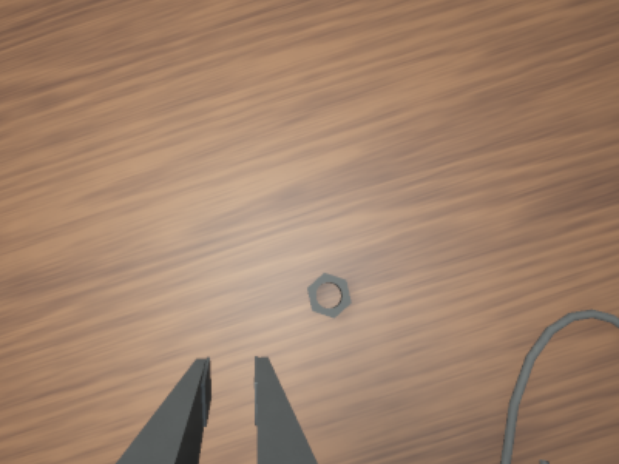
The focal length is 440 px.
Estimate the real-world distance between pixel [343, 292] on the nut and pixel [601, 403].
From pixel [343, 292] on the nut to pixel [601, 403] it is 0.213 m.
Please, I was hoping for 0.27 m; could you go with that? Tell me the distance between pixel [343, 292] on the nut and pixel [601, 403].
The vector from pixel [343, 292] on the nut to pixel [601, 403] has a length of 0.213 m.
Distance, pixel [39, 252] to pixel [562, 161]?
As the crow flies, pixel [39, 252] to pixel [562, 161] is 0.462 m.
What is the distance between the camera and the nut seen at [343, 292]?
The distance from the camera to the nut seen at [343, 292] is 0.356 m.
